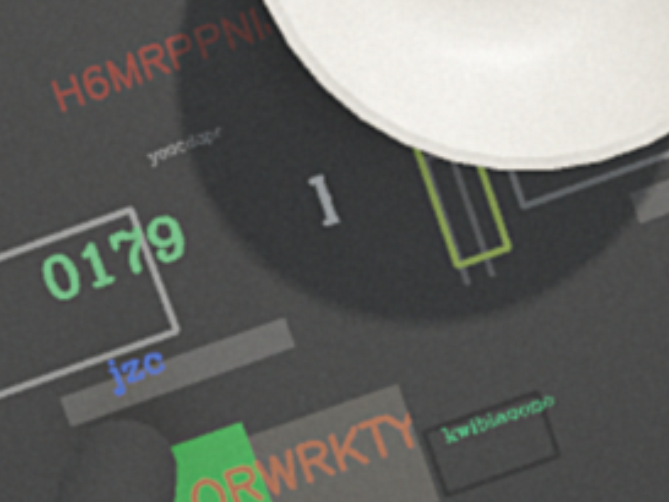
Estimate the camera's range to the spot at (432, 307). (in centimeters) 27.6 cm
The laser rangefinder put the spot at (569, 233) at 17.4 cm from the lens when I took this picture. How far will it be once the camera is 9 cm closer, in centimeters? 8.4 cm
